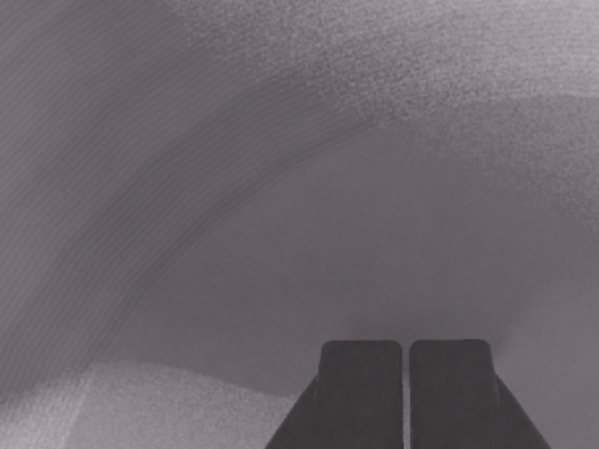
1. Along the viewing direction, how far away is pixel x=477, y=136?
About 4.7 inches
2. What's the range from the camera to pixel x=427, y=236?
About 4.8 inches
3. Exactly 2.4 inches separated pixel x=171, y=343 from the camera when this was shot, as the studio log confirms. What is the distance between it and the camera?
2.4 inches
